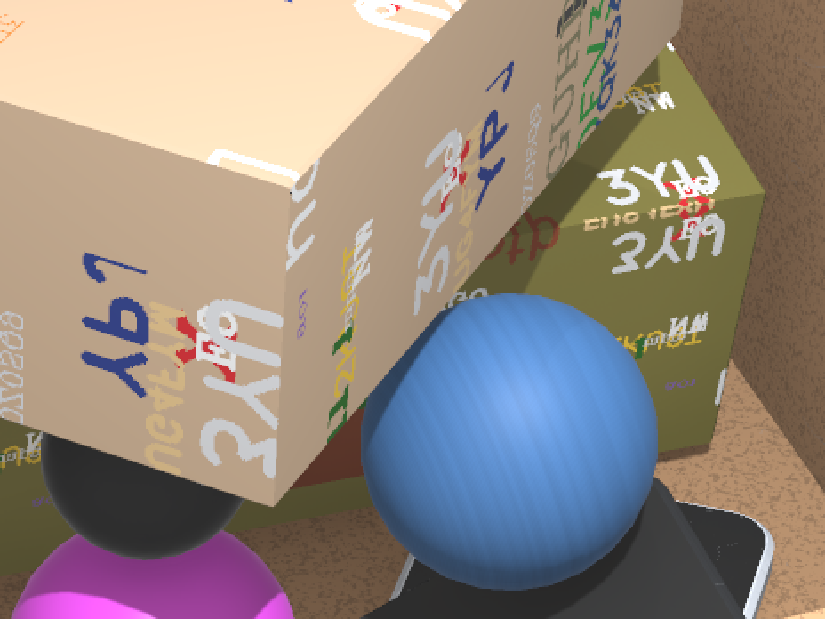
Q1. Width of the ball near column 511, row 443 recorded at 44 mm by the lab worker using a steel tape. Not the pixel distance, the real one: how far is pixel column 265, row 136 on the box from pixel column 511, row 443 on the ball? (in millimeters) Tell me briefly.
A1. 81 mm

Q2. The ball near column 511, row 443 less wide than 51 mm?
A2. Yes

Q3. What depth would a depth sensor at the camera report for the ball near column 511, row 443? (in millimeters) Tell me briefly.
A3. 625 mm from the camera.

